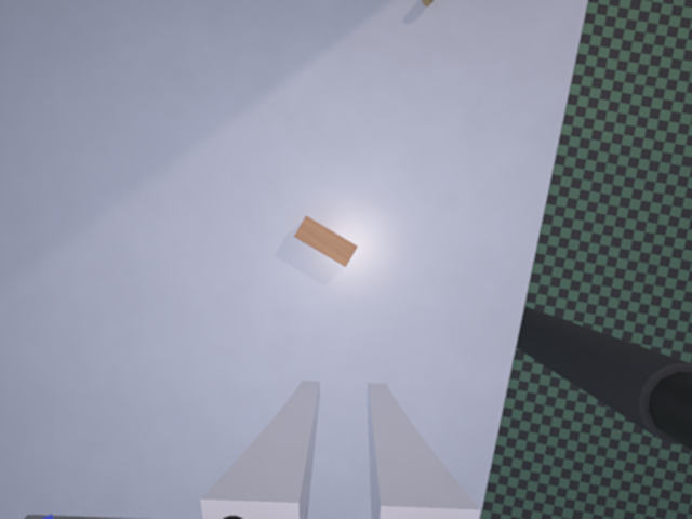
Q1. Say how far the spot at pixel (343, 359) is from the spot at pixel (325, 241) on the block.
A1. approx. 13.9 centimetres

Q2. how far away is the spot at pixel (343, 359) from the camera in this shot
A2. approx. 41.6 centimetres

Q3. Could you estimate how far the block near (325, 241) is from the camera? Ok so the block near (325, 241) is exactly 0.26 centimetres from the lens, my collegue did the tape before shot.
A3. About 39.7 centimetres, going by the photo. Is 0.26 centimetres a typo?

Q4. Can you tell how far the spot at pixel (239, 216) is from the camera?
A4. approx. 41.6 centimetres

